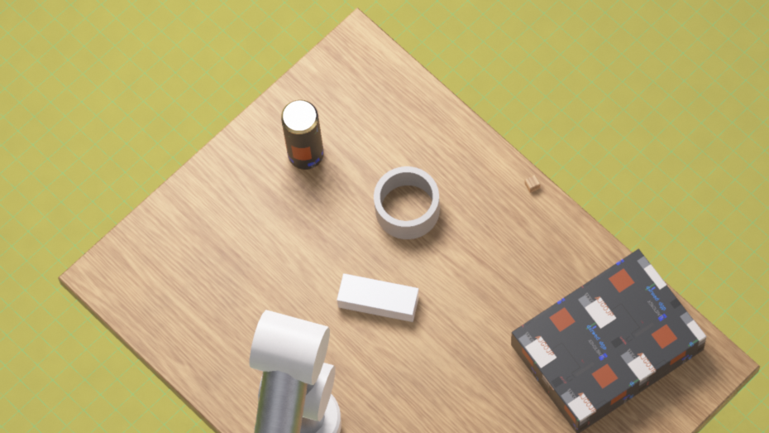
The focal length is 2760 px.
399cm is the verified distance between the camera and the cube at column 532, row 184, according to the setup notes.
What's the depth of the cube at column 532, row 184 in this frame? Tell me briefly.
The distance from the camera to the cube at column 532, row 184 is 399cm.
